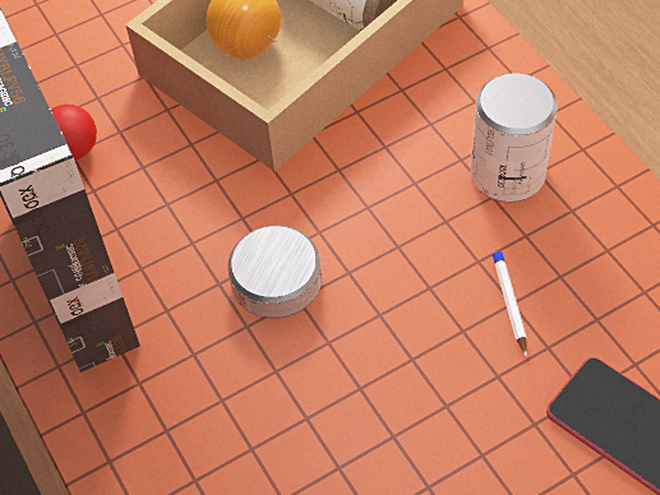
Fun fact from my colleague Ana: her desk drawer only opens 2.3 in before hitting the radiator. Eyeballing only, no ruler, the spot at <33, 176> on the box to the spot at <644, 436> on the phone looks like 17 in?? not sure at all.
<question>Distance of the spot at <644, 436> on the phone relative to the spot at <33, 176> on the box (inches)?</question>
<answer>21.4</answer>
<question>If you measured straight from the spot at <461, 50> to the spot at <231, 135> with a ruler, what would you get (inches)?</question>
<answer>10.5</answer>
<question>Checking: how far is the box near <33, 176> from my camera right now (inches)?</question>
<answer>34.2</answer>
